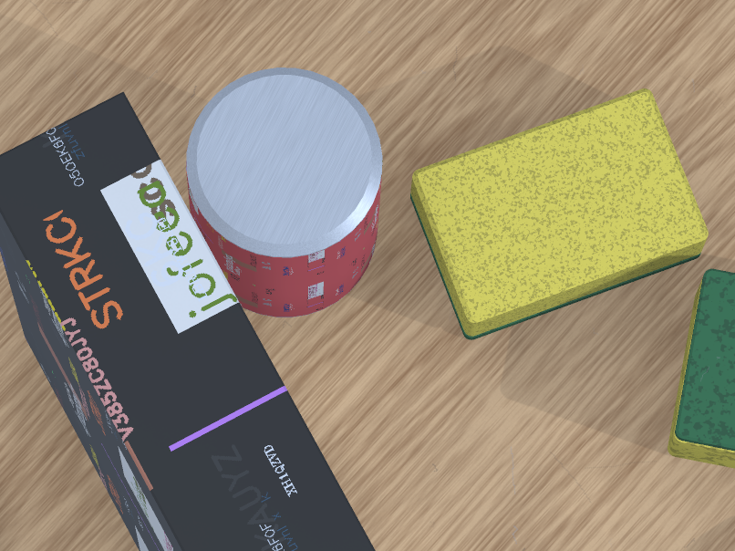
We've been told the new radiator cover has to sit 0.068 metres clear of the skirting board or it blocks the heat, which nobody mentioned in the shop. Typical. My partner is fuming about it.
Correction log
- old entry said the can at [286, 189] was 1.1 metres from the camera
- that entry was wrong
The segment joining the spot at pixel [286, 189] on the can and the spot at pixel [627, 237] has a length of 0.15 metres.
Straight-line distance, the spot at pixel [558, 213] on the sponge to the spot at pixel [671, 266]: 0.06 metres.
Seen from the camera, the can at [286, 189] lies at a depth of 1.56 metres.
